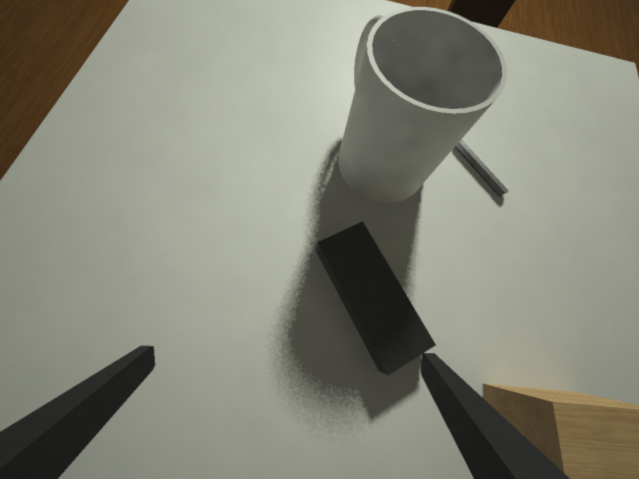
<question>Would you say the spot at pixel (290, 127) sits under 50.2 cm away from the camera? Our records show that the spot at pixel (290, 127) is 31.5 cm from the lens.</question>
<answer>Yep</answer>
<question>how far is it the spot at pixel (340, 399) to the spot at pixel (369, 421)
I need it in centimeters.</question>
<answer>2.9 cm</answer>
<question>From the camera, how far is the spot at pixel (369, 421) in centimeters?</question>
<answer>22.7 cm</answer>
